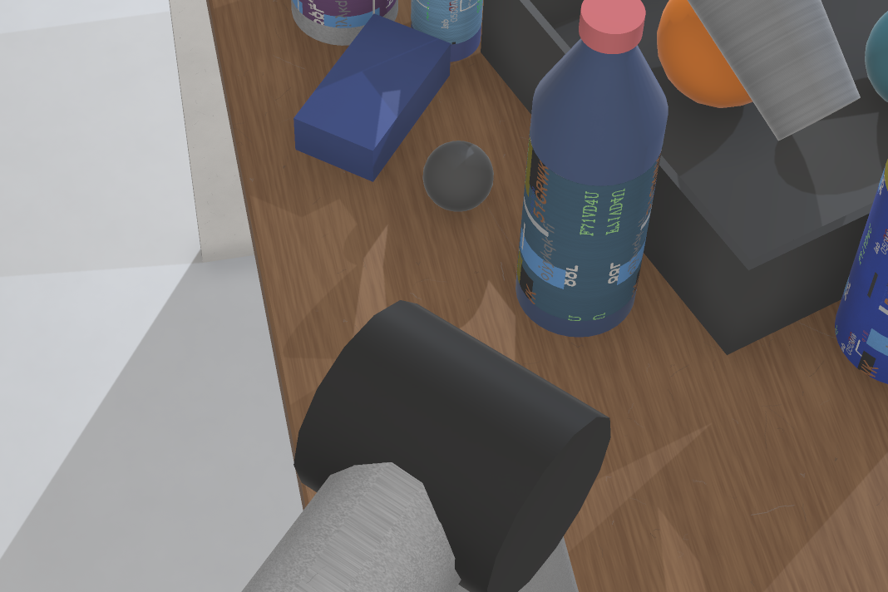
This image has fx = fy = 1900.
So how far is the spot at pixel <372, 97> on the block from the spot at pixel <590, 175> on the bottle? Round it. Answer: About 0.21 meters
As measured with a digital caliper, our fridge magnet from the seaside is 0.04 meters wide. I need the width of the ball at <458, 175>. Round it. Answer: About 0.04 meters
